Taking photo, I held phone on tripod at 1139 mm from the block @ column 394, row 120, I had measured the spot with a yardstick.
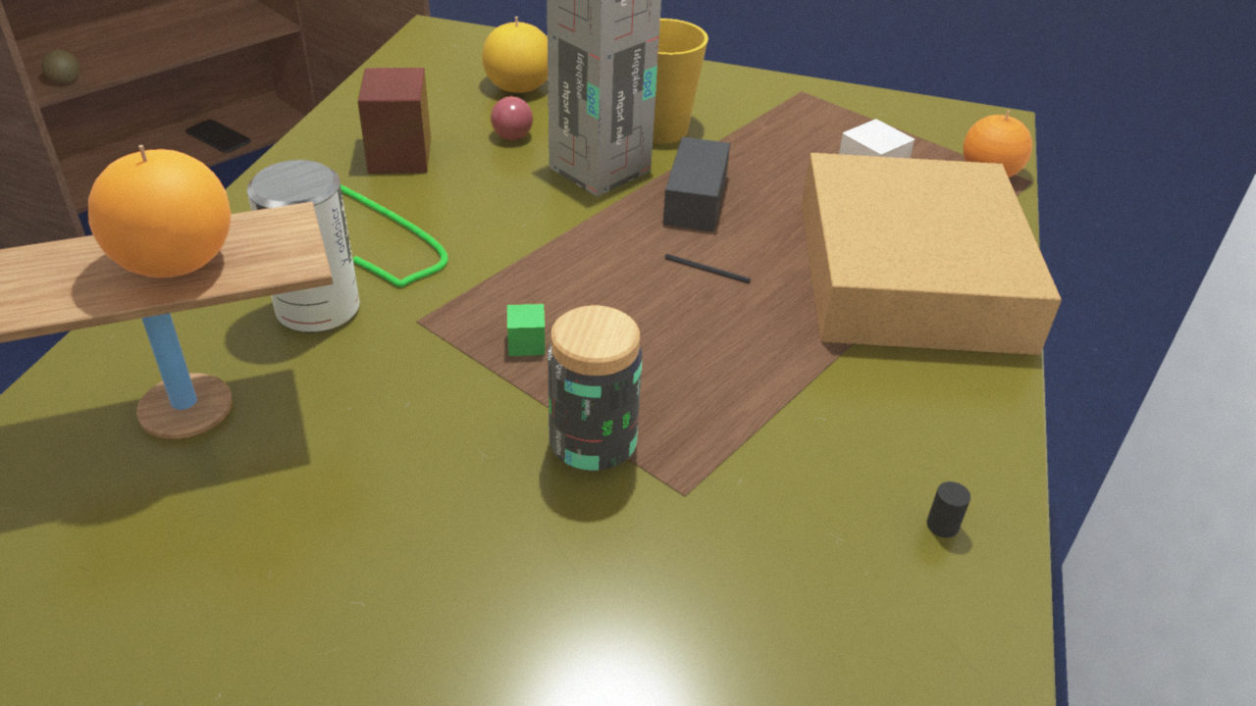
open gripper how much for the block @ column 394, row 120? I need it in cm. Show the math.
Depth = 113.9 cm (given)
Edges: (360, 122), (428, 118)
Size in the image = sqrt((428 - 360)^2 + (122 - 118)^2) = 68 px
Focal length: about 1050 px
Real size = depth * size in the image / focal length = 113.9 * 68 / 1050 = 7.4 cm
